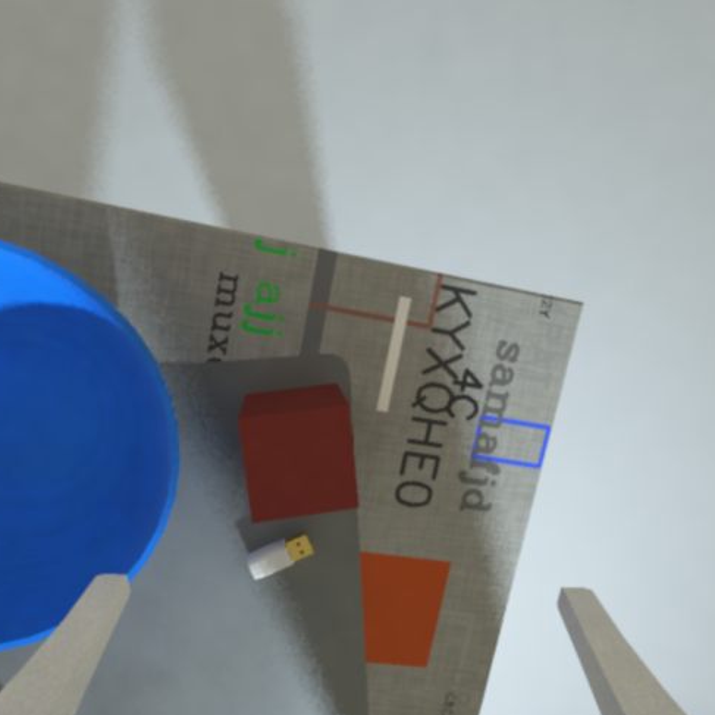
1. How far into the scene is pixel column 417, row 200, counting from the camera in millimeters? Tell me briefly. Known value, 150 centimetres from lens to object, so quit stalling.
It's 1500 millimeters away.
